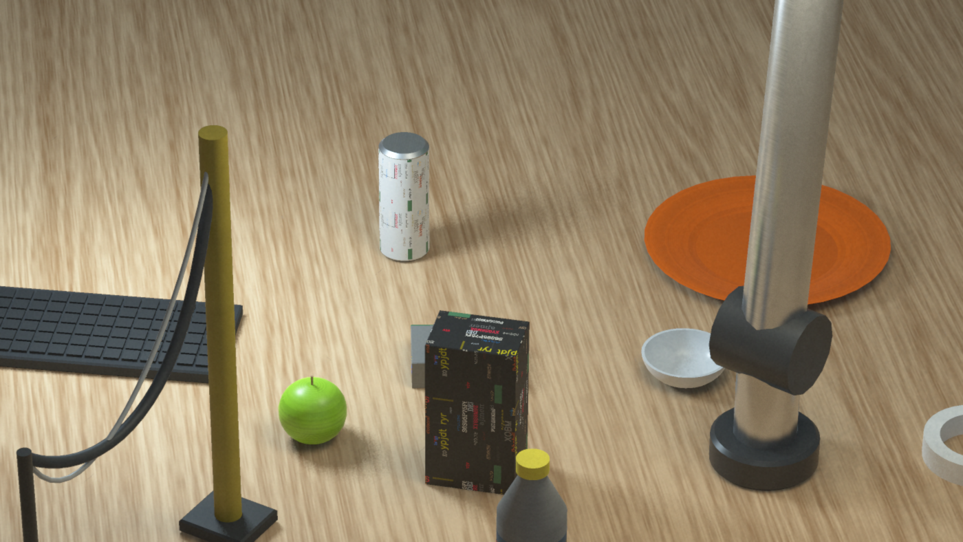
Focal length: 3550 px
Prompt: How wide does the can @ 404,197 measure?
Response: 0.05 m

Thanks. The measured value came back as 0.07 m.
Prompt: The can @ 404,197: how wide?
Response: 0.07 m

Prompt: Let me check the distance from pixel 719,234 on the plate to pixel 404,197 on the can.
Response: 0.47 m

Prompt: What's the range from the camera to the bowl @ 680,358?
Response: 4.85 m

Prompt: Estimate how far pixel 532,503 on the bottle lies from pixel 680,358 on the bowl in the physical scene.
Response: 0.67 m

